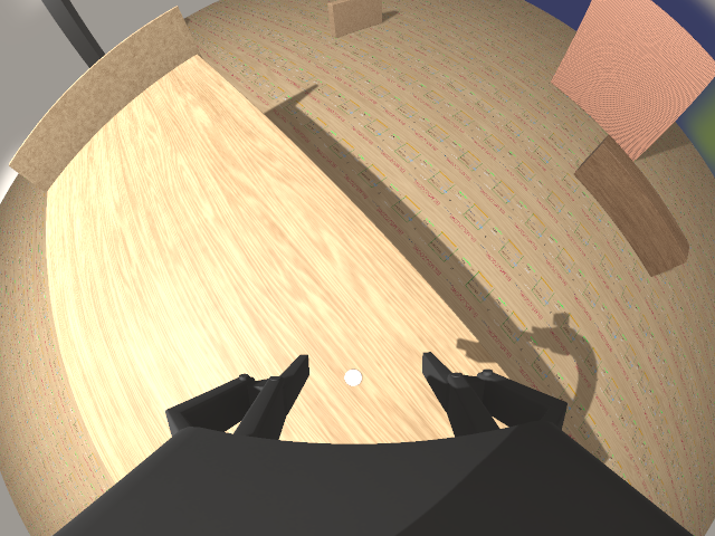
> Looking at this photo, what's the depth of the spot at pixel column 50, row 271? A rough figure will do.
About 47 cm
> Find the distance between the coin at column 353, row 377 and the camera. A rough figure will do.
About 39 cm
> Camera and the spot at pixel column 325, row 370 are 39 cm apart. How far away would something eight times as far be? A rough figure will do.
312 cm
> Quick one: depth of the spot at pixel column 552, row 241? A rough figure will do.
About 107 cm
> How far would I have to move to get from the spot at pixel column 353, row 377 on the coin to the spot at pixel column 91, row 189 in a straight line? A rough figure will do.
About 87 cm
